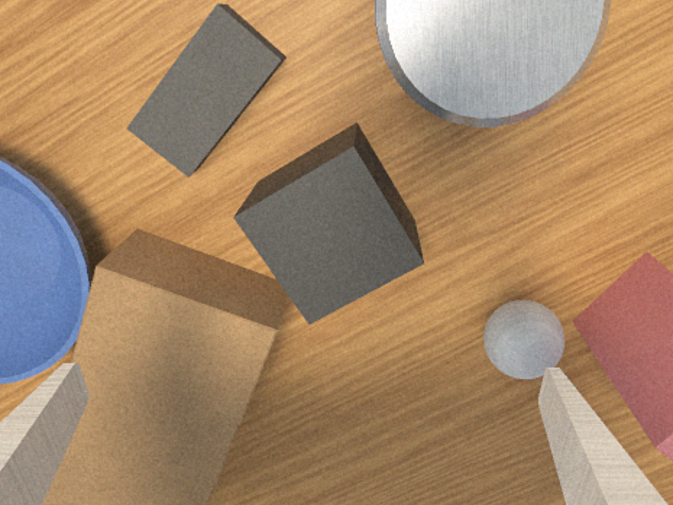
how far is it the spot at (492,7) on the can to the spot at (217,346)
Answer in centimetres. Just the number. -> 17
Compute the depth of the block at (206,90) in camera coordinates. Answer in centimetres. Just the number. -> 24.2
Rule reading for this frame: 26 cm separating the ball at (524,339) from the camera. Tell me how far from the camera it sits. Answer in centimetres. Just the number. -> 26
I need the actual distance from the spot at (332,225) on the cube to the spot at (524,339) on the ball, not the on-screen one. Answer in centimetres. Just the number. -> 10.4
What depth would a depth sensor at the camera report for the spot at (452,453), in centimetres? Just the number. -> 32.7
